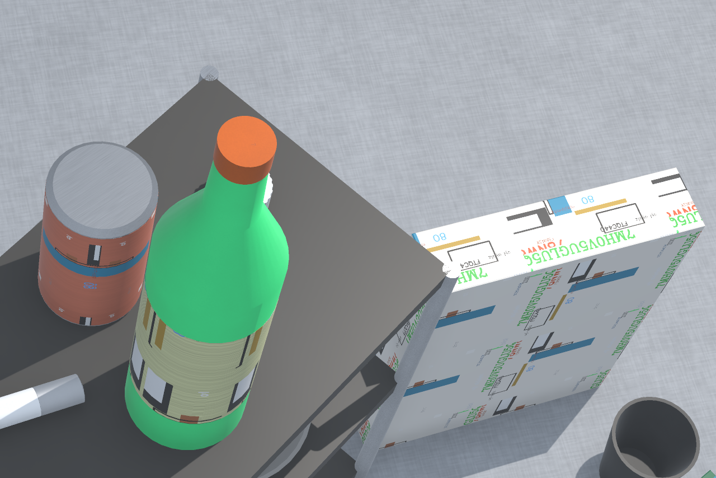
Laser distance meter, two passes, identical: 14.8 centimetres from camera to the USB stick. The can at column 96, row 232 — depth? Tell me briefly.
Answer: 117.6 centimetres or so.
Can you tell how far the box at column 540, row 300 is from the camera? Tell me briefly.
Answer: Maybe 149.8 centimetres.
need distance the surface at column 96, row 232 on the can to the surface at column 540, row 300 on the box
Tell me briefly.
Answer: Estimated: 43.4 centimetres.
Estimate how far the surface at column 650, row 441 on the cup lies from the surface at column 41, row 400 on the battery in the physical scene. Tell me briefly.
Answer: Looks like 63.4 centimetres.
